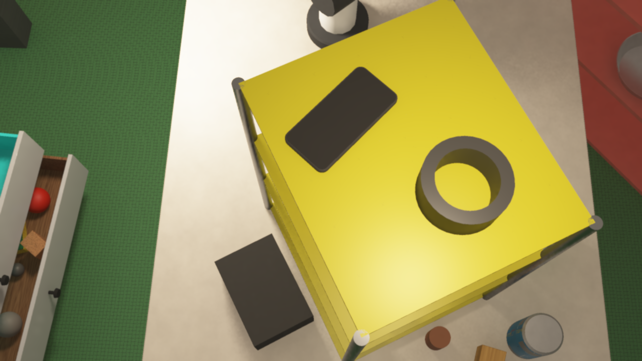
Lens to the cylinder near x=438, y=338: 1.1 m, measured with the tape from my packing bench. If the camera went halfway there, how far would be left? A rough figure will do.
0.55 m.

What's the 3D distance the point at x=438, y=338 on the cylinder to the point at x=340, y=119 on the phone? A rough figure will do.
Around 0.53 m.

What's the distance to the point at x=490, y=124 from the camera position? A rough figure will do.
Around 0.75 m.

